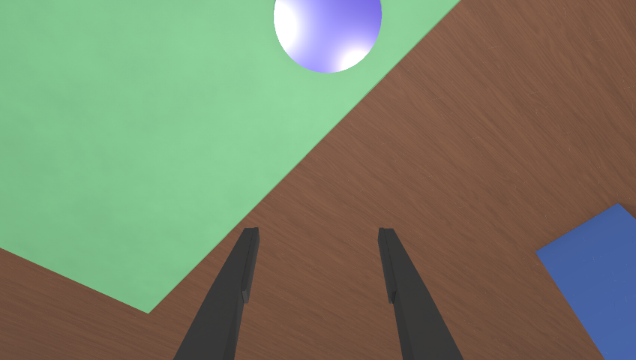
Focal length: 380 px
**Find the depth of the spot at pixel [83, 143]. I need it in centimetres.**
Its depth is about 42.5 cm.

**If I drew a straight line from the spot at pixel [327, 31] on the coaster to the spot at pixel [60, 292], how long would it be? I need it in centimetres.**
About 206.9 cm apart.

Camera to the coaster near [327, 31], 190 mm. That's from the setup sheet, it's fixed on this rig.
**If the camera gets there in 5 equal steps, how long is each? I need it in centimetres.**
It works out to 3.8 cm.

